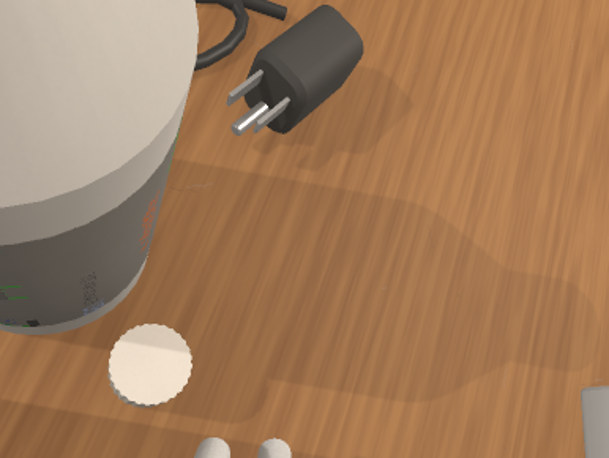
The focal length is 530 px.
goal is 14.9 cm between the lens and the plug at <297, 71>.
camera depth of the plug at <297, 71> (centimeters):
18
